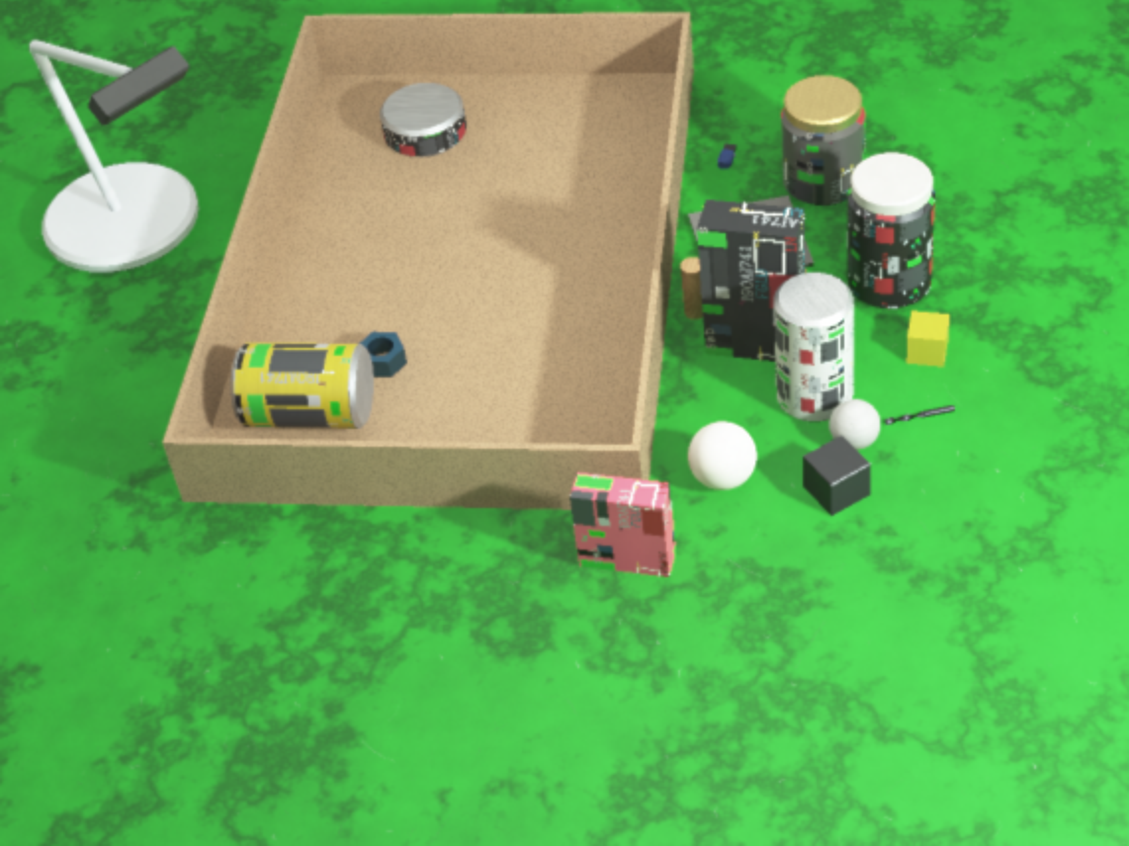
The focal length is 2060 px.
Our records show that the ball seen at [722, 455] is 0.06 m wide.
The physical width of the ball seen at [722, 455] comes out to 0.06 m.
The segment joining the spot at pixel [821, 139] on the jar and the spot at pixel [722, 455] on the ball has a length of 0.42 m.
